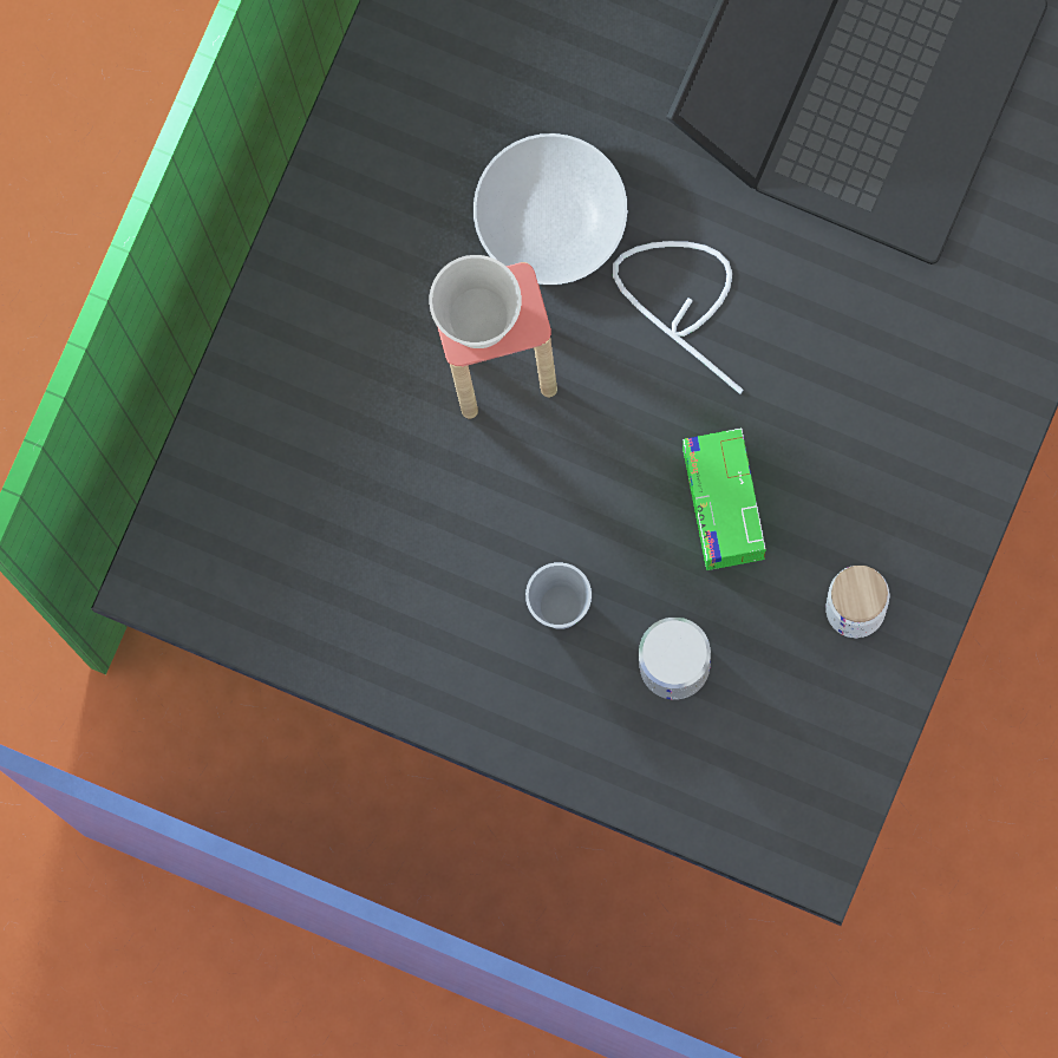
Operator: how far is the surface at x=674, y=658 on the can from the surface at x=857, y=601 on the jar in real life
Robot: 0.6 ft
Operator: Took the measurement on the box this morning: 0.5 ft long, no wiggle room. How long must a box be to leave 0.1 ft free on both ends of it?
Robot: 0.7 ft
